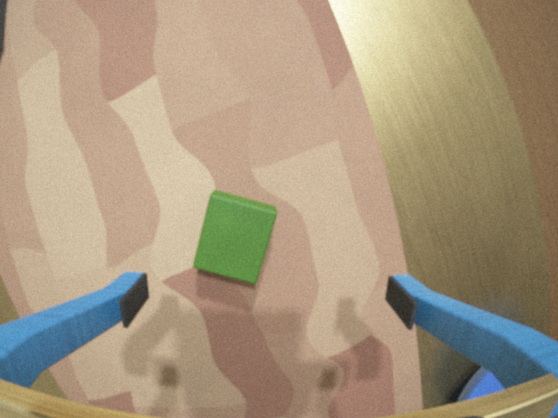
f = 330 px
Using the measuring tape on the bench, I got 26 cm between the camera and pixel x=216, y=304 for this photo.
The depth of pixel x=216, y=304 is 26 cm.
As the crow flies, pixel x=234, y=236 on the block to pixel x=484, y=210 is 22 cm.
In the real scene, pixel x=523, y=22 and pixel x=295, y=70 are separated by 176 cm, point to point.
